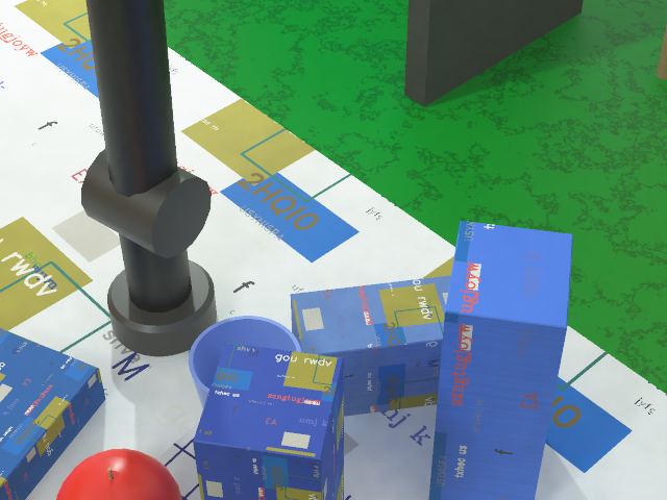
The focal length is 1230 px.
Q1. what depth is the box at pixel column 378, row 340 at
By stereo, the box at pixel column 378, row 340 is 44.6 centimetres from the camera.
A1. 44.6 centimetres.

